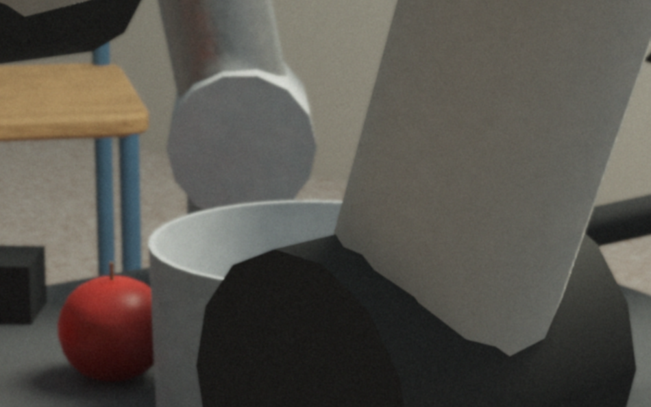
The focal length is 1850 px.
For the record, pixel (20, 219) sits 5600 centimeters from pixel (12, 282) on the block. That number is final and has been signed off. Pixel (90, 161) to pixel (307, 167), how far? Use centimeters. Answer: 314.5 centimeters.
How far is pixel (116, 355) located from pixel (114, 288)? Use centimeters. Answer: 3.8 centimeters.
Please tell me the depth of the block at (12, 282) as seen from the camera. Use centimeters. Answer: 113.3 centimeters.
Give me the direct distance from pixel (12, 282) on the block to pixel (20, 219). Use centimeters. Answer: It looks closer to 264.3 centimeters, so I'd double-check that 5600 centimeters.
